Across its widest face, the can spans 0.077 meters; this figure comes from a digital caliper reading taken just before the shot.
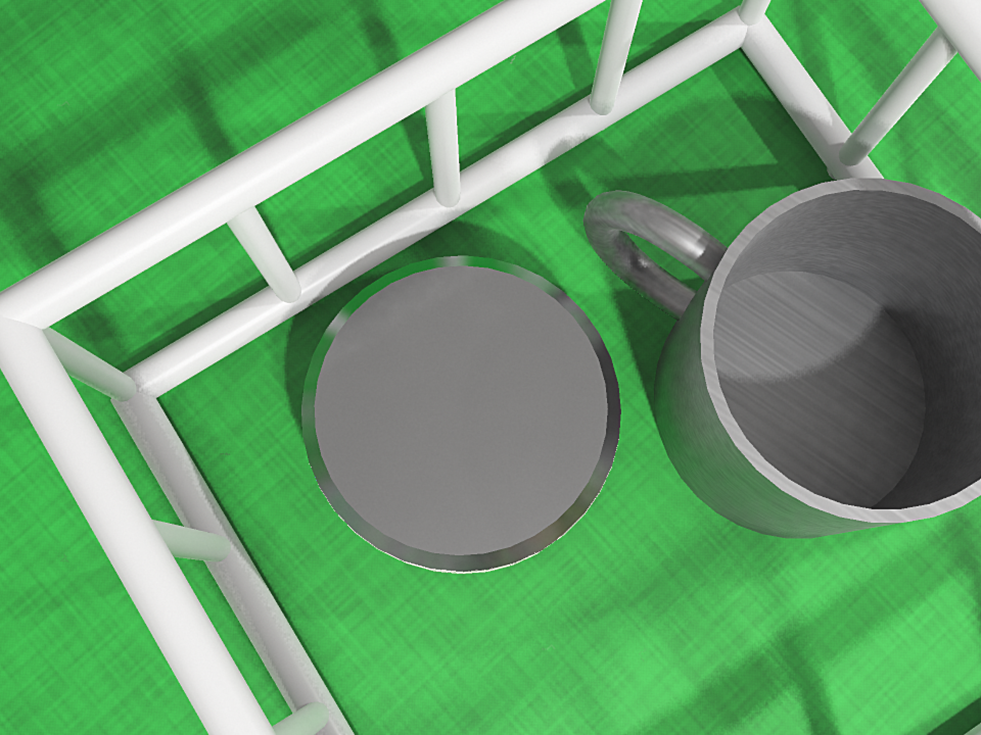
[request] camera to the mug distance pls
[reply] 0.319 meters
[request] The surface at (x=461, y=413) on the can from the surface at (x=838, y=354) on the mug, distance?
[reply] 0.107 meters
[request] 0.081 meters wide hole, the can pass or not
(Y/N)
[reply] Y
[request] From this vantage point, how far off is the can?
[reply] 0.285 meters
